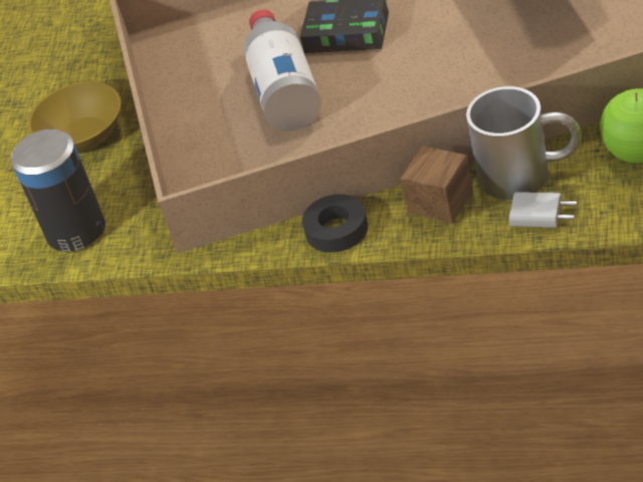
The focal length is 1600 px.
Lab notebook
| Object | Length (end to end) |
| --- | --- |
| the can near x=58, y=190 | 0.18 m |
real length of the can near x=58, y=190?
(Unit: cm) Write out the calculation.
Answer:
Real size = 18.0 cm (your figure)
So the length is 18.0 cm.
